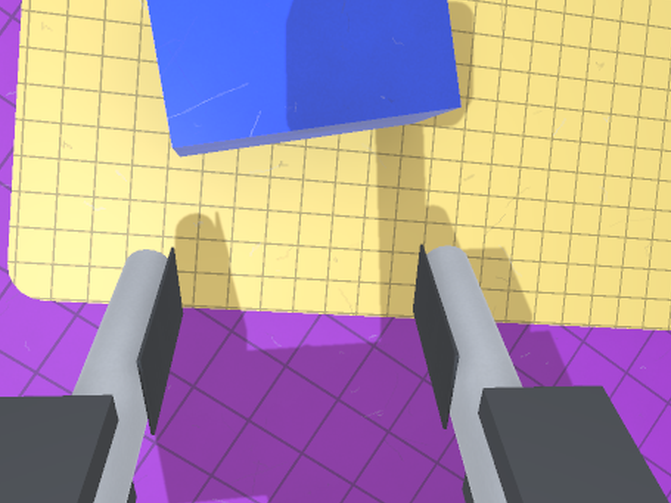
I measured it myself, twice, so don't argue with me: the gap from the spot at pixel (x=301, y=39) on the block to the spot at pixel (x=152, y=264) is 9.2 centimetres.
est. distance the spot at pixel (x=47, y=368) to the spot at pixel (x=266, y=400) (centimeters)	9.4
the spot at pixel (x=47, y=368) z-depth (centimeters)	25.8
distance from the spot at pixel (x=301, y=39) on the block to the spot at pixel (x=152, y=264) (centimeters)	9.2
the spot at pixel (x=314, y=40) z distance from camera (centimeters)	21.2
